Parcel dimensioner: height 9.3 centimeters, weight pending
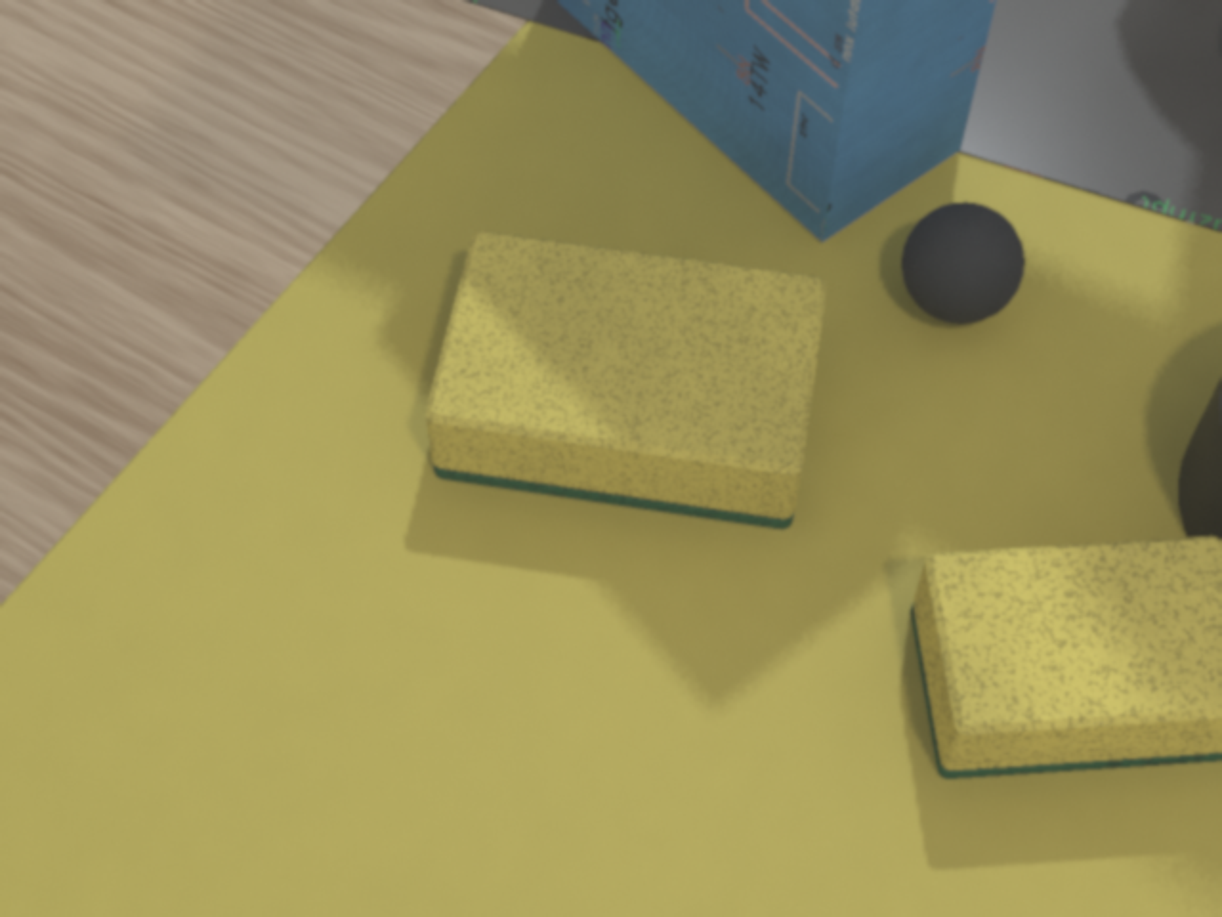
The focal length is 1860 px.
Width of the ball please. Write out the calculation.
Depth ≈ 59.9 cm
Edge pixels: (902, 263), (1024, 263)
Apparent size = 1024 - 902 = 122 px
Actual size = depth × apparent size / focal length = 59.9 × 122 / 1860 = 3.9 cm
